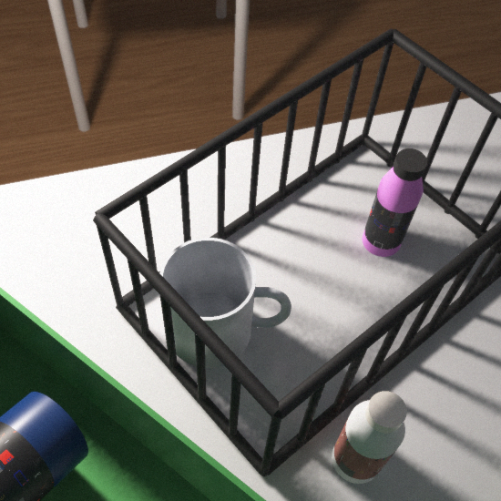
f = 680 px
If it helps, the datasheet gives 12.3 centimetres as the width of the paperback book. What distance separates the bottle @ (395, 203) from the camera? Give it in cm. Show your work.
Actual size ≈ 4.1 cm
Opposite edges: (377, 194), (415, 210)
Size in pixels = √((415 - 377)² + (210 - 194)²) = 41 px
Distance from the camera = focal length × actual size / size in pixels = 680 × 4.1 / 41 = 68.0 cm
